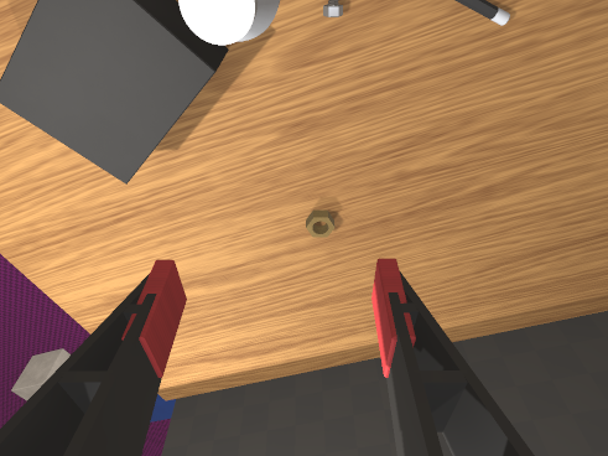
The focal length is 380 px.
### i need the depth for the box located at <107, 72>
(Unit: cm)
25.1 centimeters

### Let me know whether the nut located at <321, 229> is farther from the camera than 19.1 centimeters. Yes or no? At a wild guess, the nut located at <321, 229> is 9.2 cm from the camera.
yes

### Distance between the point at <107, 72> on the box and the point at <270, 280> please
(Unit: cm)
27.8 centimeters

